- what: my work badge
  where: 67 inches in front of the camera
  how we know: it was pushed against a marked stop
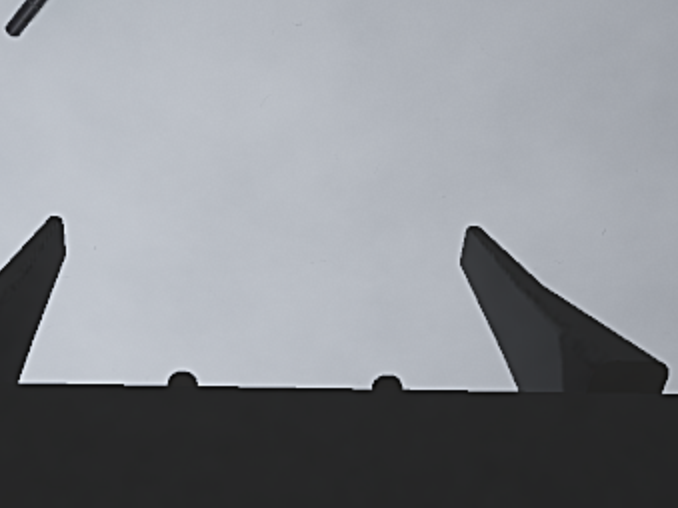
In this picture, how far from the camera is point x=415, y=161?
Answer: 11.3 inches
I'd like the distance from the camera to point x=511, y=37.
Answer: 10.2 inches
